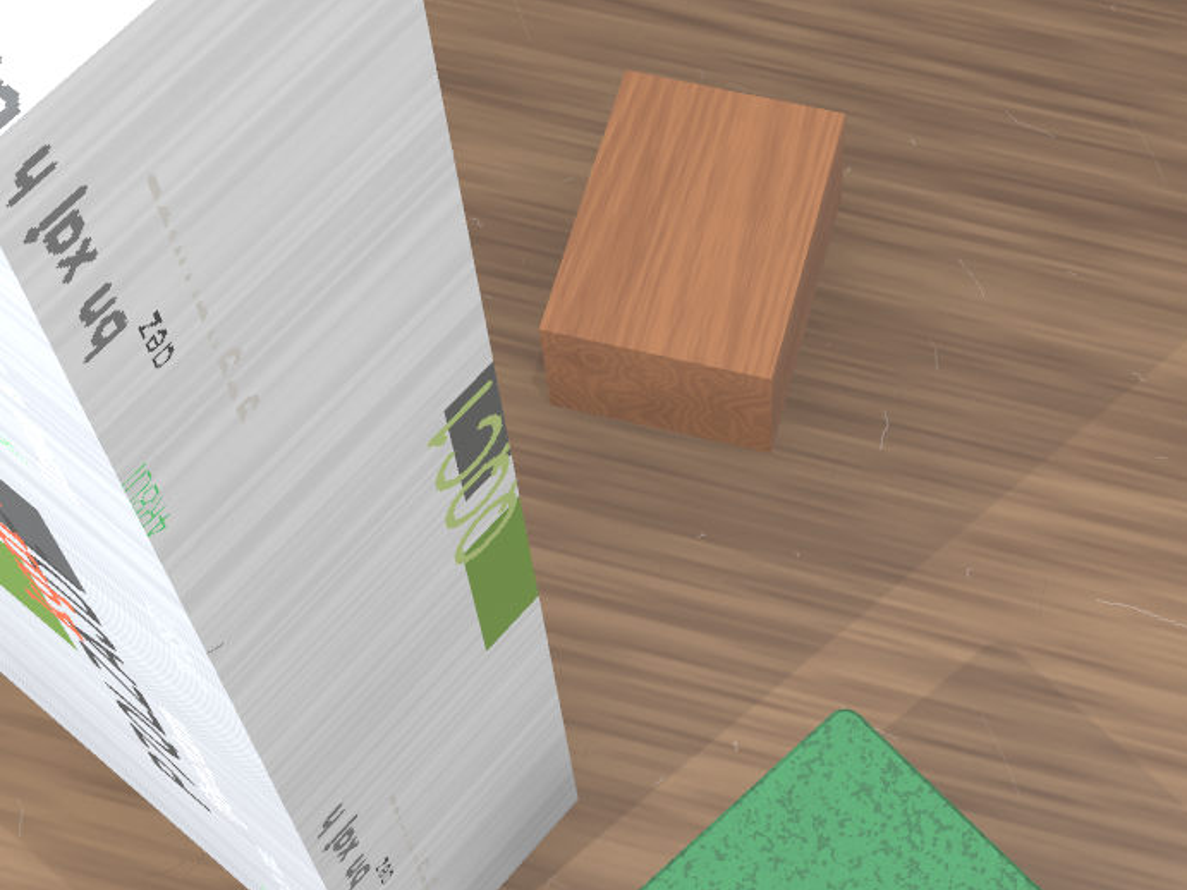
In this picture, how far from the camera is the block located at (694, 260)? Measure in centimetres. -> 52.4
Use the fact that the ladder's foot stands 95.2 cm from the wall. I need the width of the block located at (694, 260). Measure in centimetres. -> 5.4
